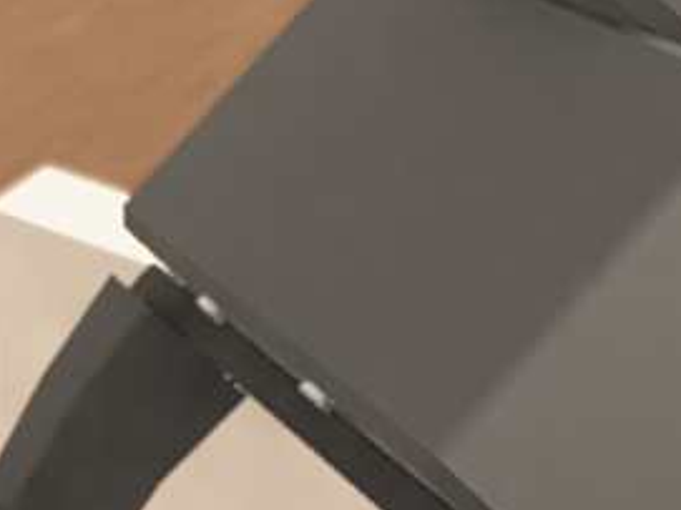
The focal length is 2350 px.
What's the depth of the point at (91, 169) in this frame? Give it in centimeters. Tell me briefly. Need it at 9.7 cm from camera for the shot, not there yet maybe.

The camera sees the point at (91, 169) at a depth of 232.6 cm.

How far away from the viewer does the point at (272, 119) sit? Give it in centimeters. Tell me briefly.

The point at (272, 119) has a depth from the camera of 34.1 cm.

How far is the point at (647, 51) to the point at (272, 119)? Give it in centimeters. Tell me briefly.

The point at (647, 51) and the point at (272, 119) are 6.8 cm apart.

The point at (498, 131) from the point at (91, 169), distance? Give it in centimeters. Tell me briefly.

Between the point at (498, 131) and the point at (91, 169), the distance is 204.2 cm.

